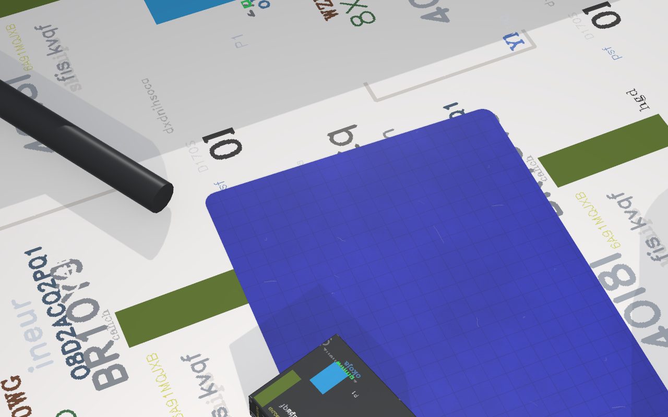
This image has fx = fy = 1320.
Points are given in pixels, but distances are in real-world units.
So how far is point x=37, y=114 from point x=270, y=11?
218 mm
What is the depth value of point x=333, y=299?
922 mm
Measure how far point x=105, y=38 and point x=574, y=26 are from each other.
382 mm
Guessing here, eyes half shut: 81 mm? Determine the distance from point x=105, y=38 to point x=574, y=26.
382 mm
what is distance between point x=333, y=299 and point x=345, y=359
70 mm
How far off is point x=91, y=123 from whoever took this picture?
1013 mm
